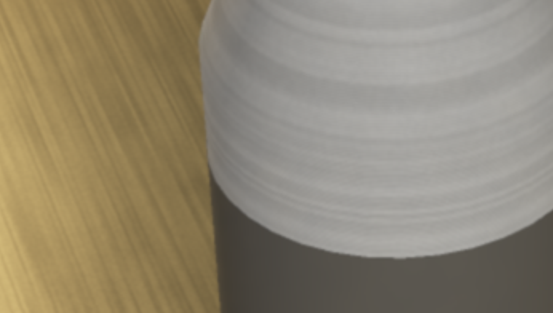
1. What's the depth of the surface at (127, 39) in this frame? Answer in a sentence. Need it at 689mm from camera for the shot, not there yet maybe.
The distance between the lens and the surface at (127, 39) is 558mm.
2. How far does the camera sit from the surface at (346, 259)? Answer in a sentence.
The range from the camera to the surface at (346, 259) is 348mm.
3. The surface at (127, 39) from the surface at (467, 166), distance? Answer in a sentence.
Measured point to point, the surface at (127, 39) and the surface at (467, 166) are 226mm apart.
